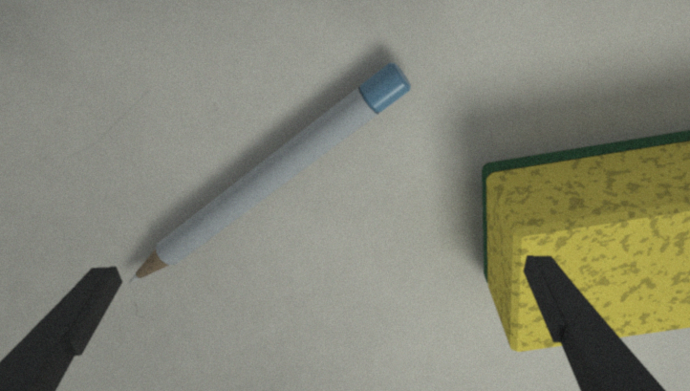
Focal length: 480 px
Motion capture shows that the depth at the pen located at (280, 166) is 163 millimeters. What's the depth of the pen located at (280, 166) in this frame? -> 163 millimeters
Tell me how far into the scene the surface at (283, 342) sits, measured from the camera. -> 233 millimeters
